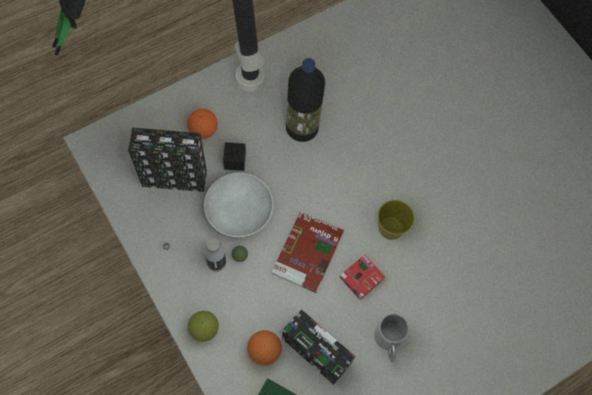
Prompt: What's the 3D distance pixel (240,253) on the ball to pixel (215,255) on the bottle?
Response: 0.09 metres

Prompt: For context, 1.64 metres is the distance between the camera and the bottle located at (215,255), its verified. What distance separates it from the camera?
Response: 1.64 metres

